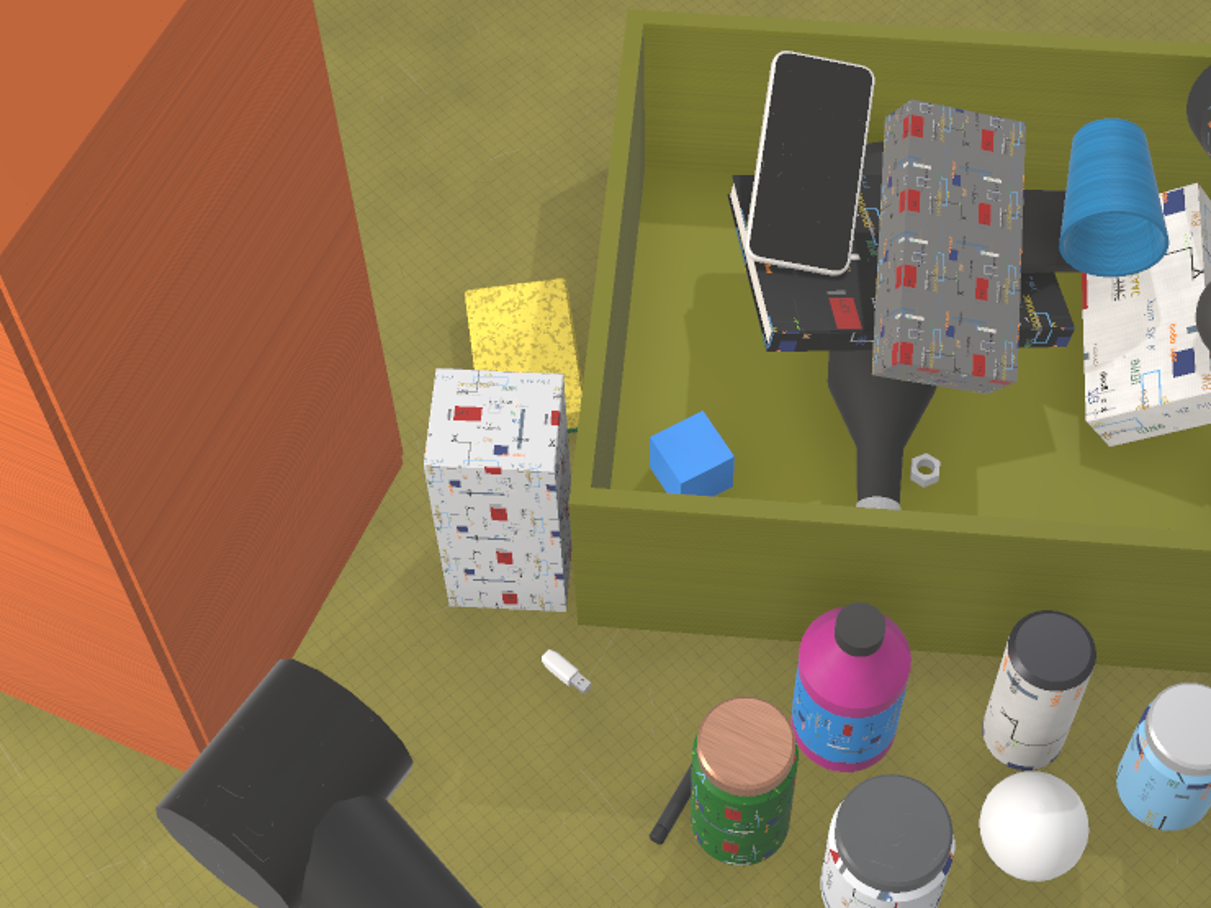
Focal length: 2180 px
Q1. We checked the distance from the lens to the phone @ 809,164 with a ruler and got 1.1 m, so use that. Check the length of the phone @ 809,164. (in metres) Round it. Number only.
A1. 0.1

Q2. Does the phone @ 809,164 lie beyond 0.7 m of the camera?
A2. yes

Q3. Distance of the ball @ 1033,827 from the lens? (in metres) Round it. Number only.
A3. 1

